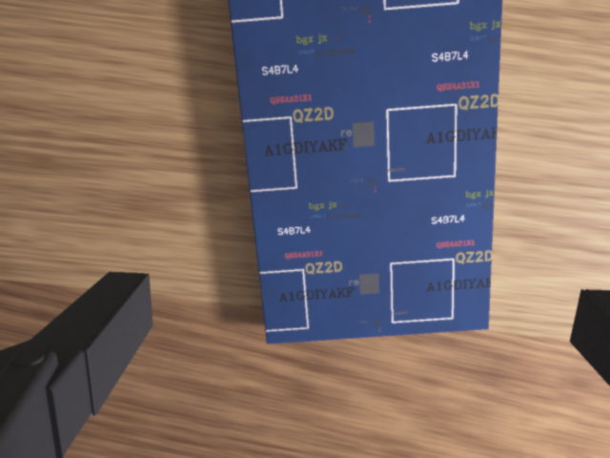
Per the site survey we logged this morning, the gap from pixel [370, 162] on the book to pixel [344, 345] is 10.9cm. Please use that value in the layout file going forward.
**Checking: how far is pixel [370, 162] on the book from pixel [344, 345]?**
10.9cm

